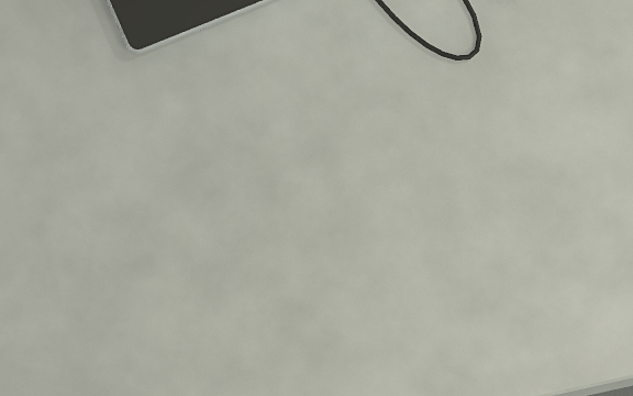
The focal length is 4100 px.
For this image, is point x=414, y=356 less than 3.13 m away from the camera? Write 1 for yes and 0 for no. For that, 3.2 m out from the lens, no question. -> 0
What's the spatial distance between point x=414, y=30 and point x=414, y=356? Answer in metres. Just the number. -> 0.27
